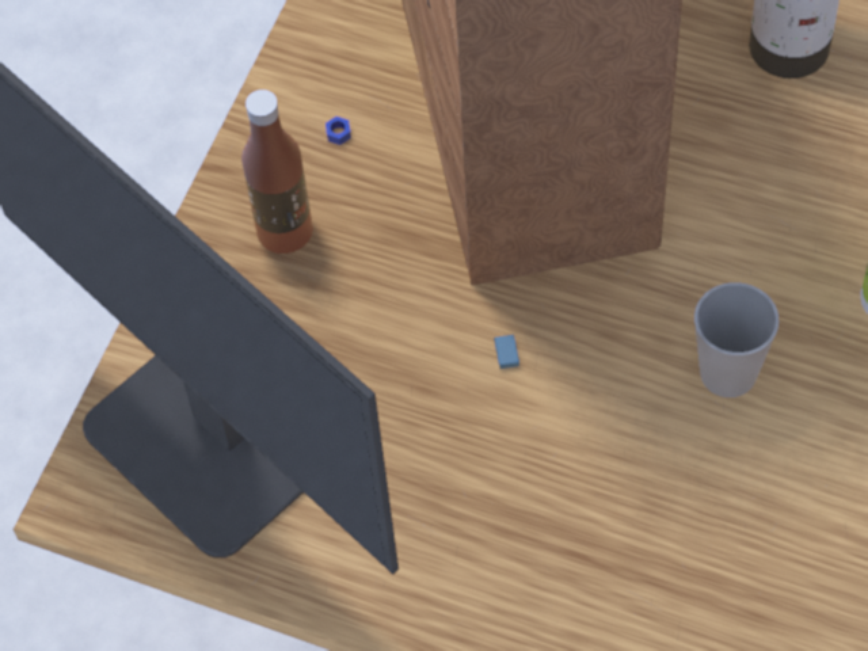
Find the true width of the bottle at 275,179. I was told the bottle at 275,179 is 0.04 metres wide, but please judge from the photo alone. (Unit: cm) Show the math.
Distance ≈ 228.8 cm
Edge pixels: (244, 176), (303, 166)
Apparent size = √((303 - 244)² + (176 - 166)²) = 60 px
Focal length ≈ 2290 px
Physical size = distance · apparent size / focal length = 228.8 · 60 / 2290 = 6.0 cm
